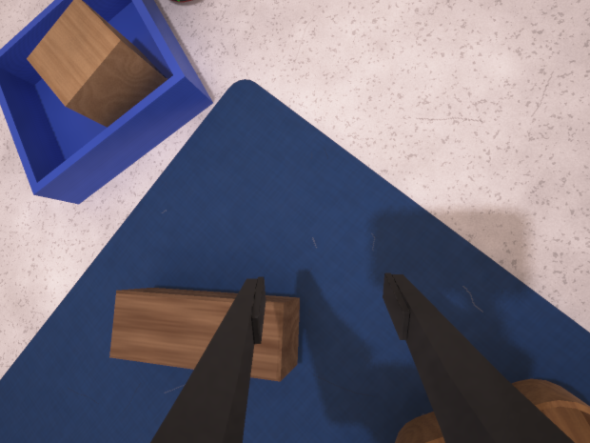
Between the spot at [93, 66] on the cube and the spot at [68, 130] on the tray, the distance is 0.08 meters.
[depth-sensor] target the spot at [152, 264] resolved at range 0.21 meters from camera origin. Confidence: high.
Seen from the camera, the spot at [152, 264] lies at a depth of 0.21 meters.
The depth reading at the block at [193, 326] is 0.16 meters.
